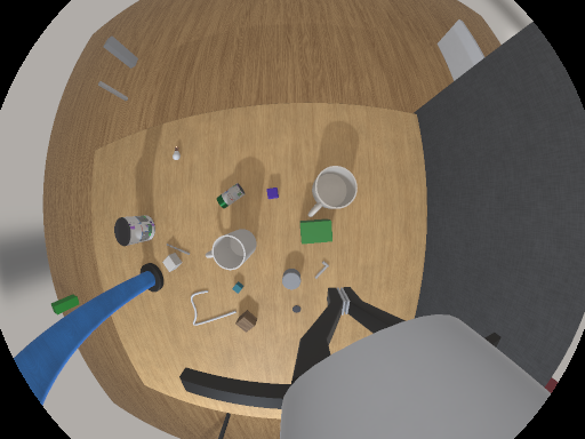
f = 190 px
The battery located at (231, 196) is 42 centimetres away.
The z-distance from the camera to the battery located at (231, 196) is 42 centimetres.
